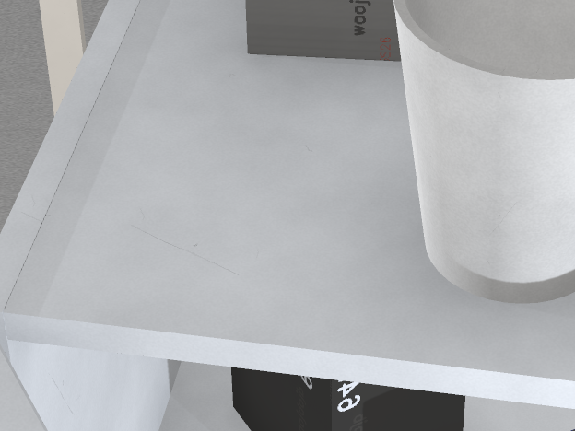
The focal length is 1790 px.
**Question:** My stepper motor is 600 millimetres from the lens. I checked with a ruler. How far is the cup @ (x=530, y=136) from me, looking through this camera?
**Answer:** 473 millimetres.

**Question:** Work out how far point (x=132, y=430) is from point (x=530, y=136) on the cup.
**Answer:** 287 millimetres.

